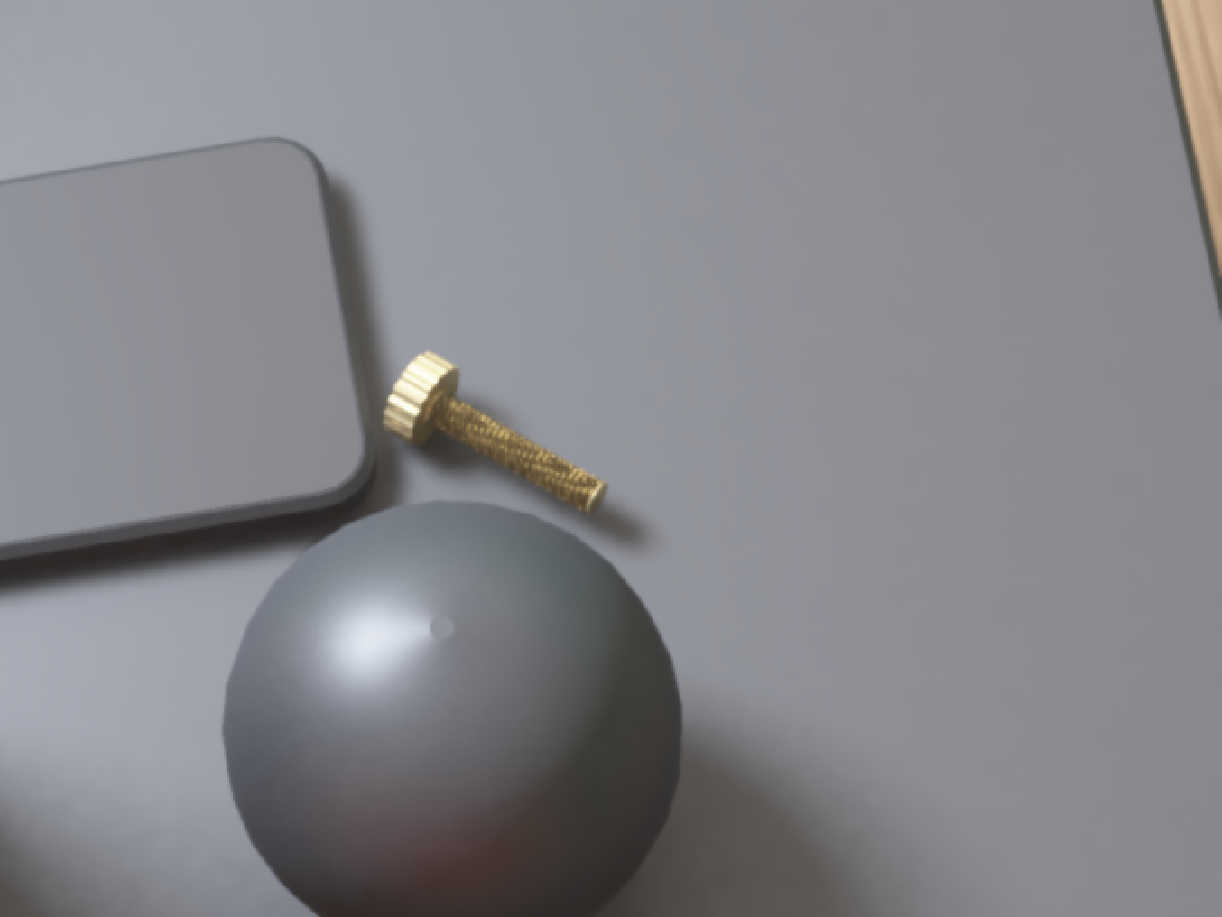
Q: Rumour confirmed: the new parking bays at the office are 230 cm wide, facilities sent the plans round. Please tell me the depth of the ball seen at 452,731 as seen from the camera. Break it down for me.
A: Actual span ≈ 6.5 cm
Edge pixels: (290, 567), (616, 894)
Span in pixels = √((616 - 290)² + (894 - 567)²) = 462 px
Focal length ≈ 4440 px
Depth = focal length × actual span / span in pixels = 4440 × 6.5 / 462 = 62.5 cm
